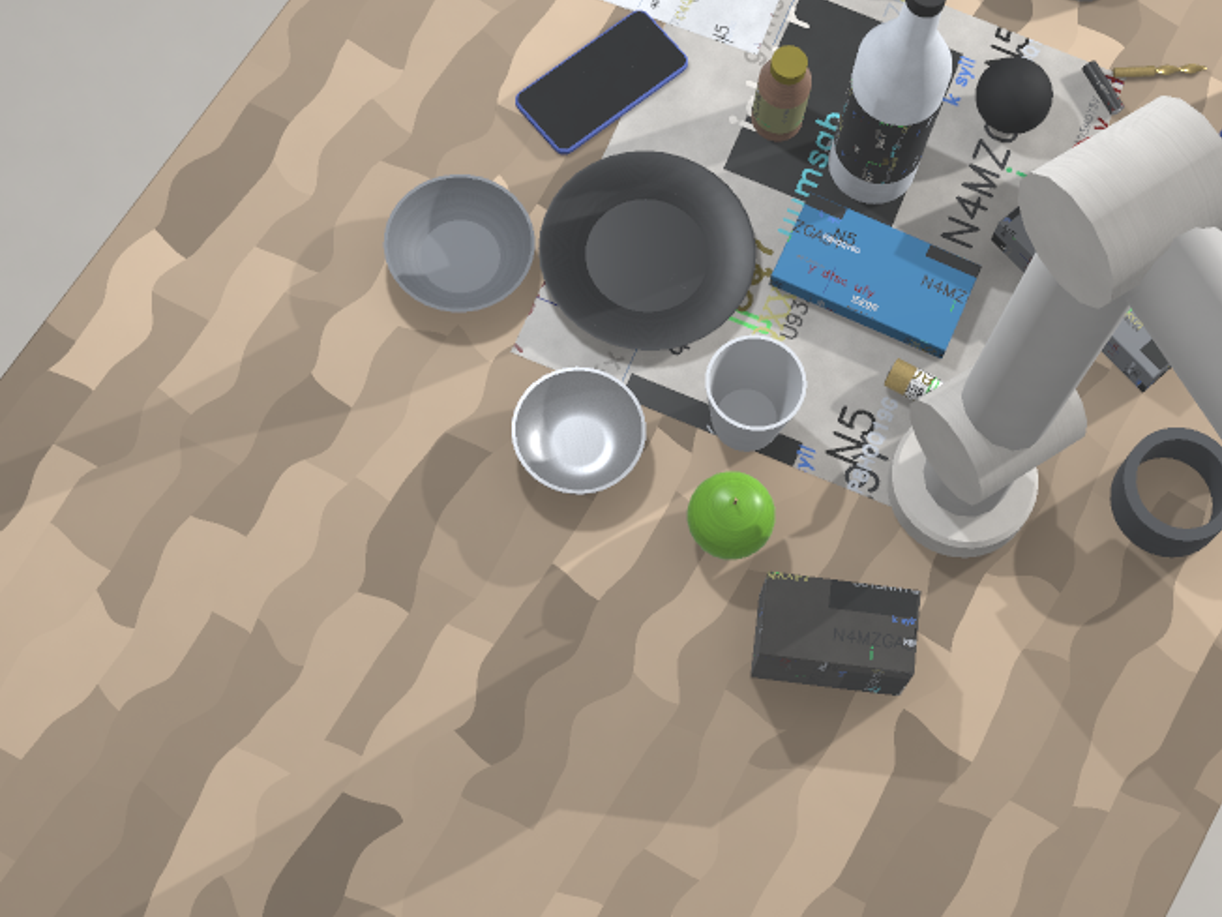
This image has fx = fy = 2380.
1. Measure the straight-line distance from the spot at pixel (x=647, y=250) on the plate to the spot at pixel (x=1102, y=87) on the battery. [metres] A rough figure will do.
0.4
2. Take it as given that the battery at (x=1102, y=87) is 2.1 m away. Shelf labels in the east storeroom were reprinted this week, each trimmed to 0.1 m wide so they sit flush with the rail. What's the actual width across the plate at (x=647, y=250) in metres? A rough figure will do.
0.2
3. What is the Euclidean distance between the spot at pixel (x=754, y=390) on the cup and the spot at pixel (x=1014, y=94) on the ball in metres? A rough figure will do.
0.3
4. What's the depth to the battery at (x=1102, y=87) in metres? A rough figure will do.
2.1
